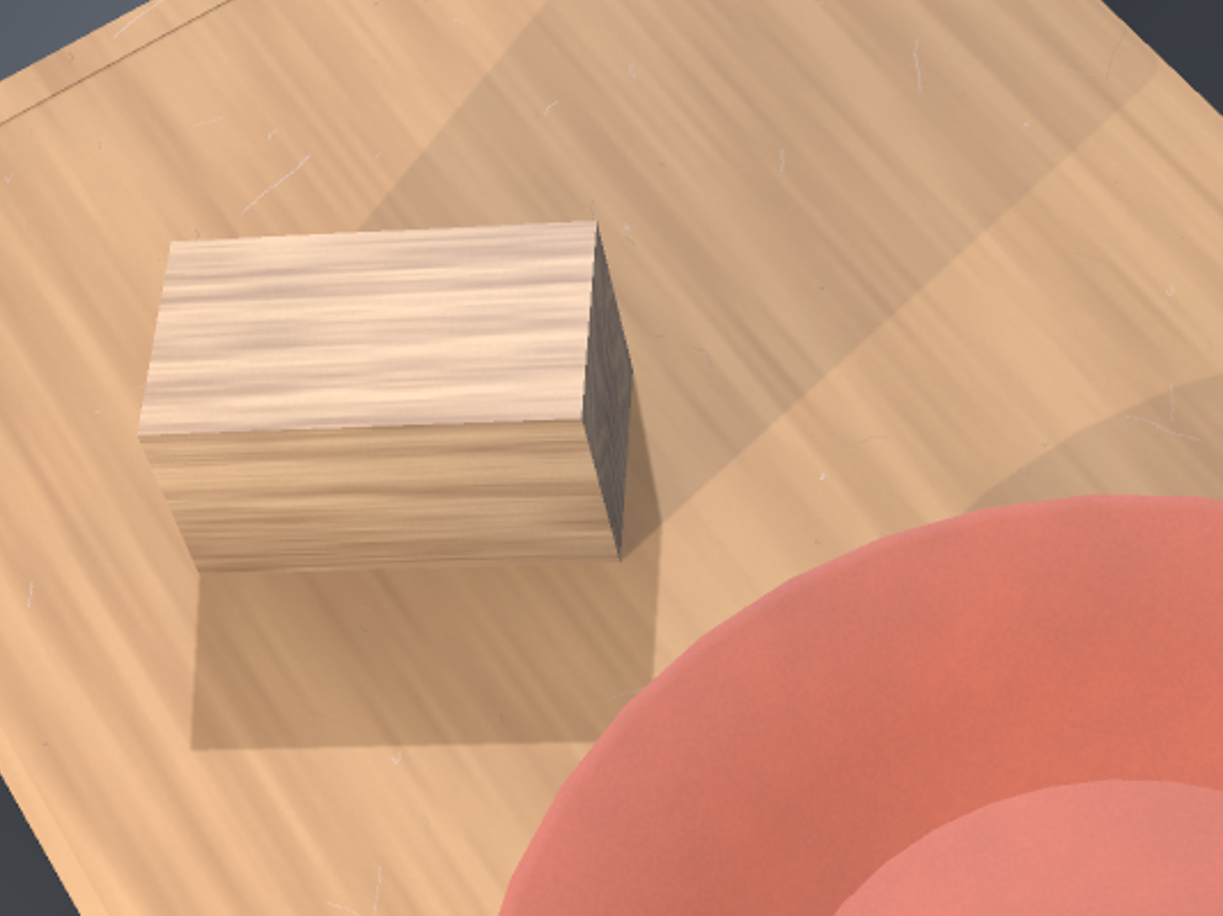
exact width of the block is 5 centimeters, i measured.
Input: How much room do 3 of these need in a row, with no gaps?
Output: That would be 15 centimeters.
